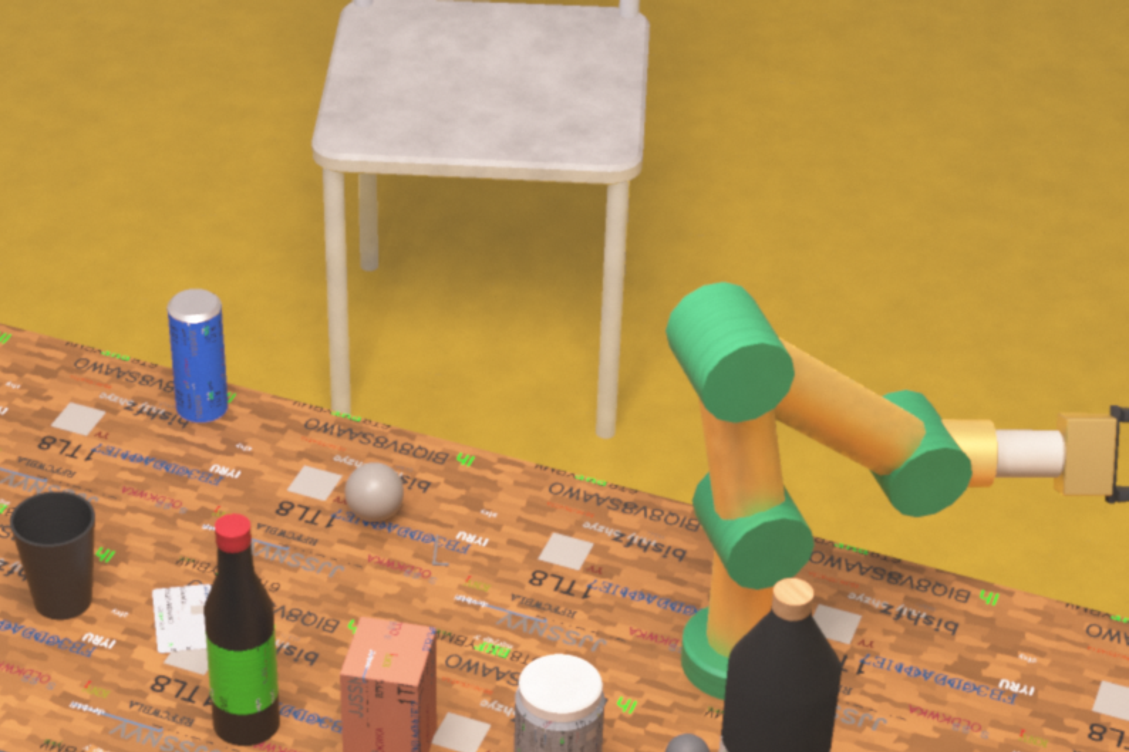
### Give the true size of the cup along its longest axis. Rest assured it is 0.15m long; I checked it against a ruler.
0.15m

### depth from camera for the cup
3.04m

